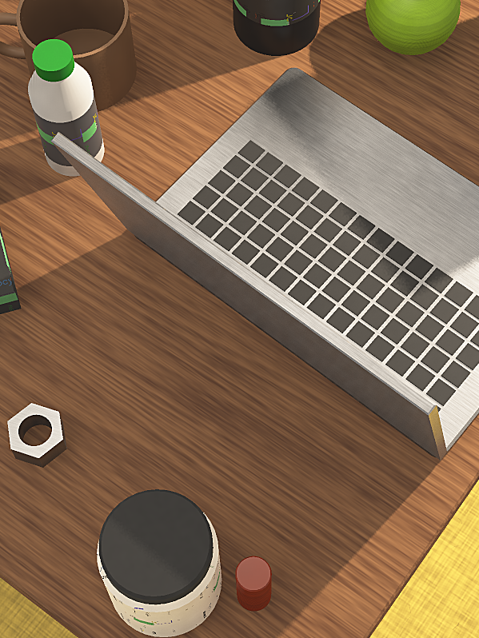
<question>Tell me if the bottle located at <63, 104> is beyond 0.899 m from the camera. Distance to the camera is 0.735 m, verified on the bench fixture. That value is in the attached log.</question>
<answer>no</answer>
